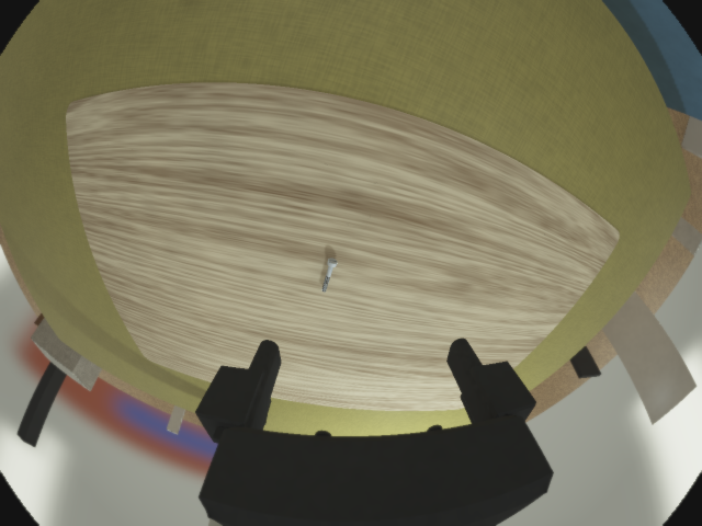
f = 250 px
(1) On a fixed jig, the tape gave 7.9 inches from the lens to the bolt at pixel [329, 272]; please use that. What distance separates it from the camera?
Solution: 7.9 inches
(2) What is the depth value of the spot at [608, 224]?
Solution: approx. 6.7 inches
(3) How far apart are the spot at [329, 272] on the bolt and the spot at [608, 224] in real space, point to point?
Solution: approx. 11.9 inches
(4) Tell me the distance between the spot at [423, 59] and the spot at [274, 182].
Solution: approx. 5 inches
